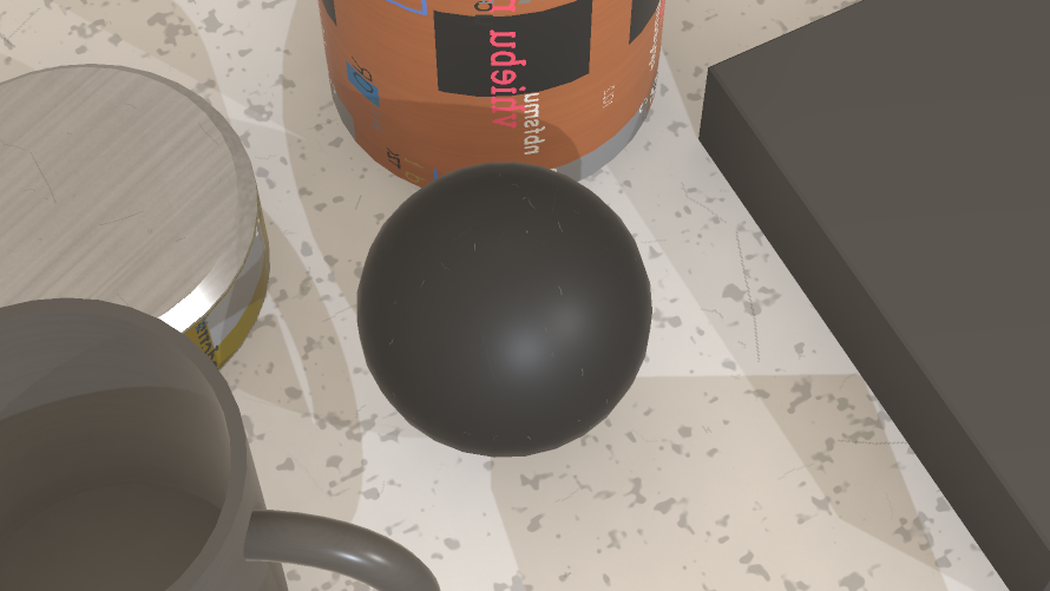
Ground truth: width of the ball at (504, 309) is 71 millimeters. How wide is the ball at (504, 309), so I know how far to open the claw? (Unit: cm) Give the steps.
Real span ≈ 7.1 cm, as given
Answer: 7.1 cm
